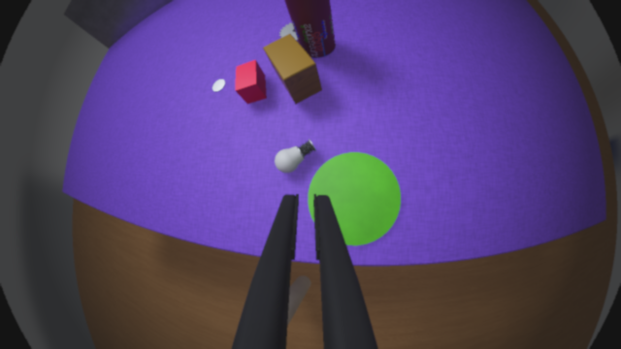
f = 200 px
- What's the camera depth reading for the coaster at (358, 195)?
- 218mm.
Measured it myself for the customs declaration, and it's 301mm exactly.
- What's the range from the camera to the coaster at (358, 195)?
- 301mm.
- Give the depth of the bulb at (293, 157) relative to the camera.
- 302mm.
